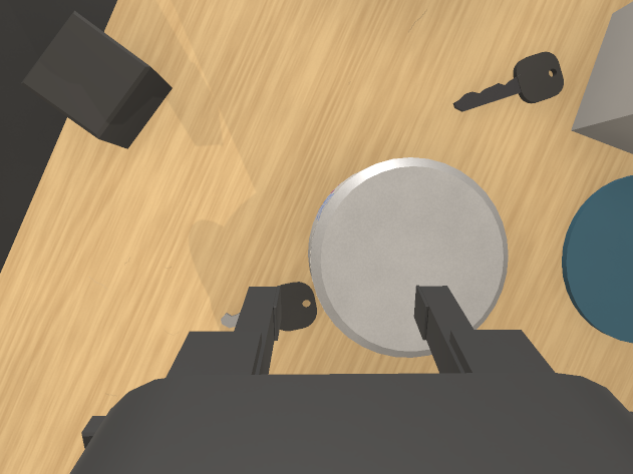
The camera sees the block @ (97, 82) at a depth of 17.7 cm.
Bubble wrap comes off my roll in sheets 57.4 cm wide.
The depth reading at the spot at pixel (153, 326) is 22 cm.
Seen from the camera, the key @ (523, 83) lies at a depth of 21.7 cm.
